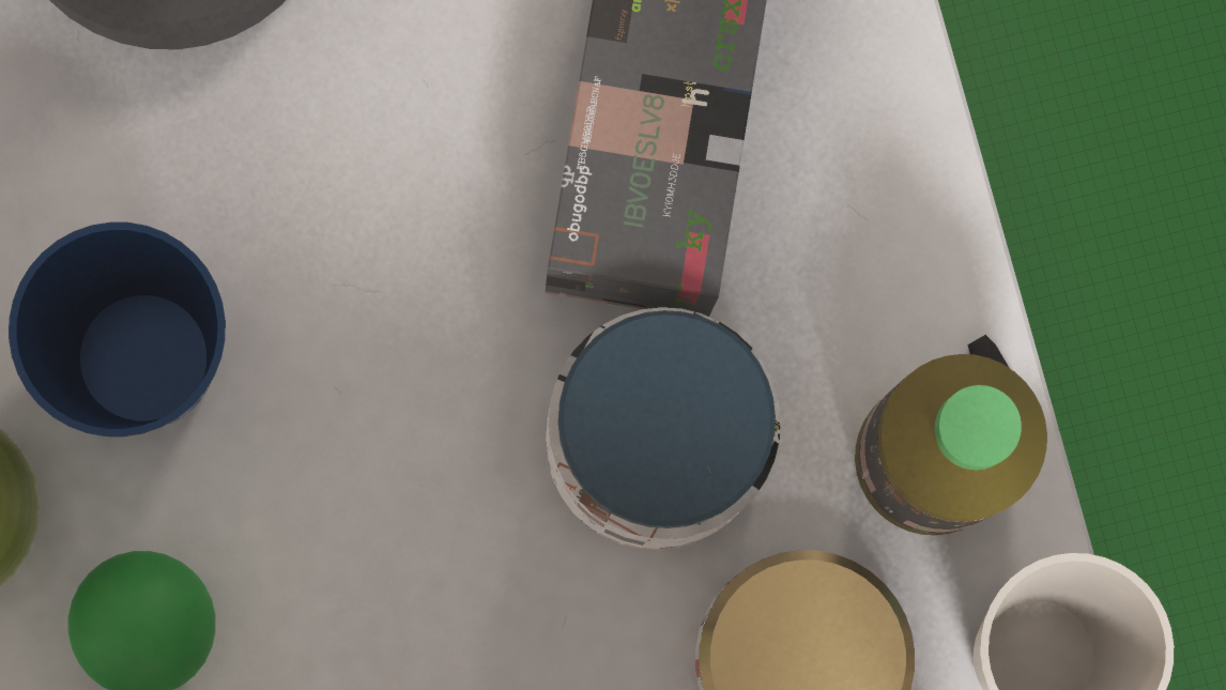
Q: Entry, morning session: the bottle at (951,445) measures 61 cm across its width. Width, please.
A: About 61 mm, going by the photo. Is 61 cm a typo?
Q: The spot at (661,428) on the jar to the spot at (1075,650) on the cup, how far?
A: I get 211 mm.
